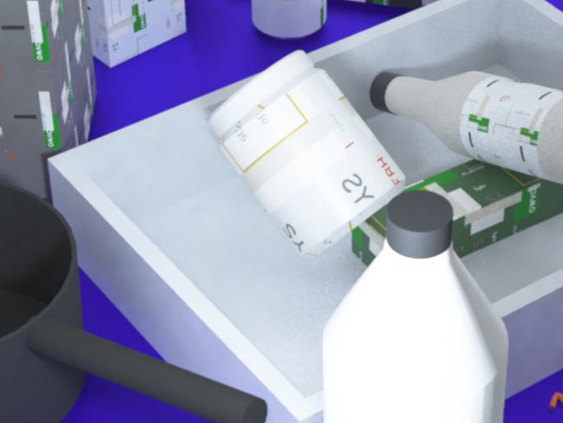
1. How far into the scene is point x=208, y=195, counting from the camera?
about 131.7 centimeters
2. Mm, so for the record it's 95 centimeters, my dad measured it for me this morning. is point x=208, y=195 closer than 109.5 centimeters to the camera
yes
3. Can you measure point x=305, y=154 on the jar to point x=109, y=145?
about 11.7 centimeters
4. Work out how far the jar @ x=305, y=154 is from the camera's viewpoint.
about 83.1 centimeters
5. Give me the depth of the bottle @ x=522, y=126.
about 86.8 centimeters
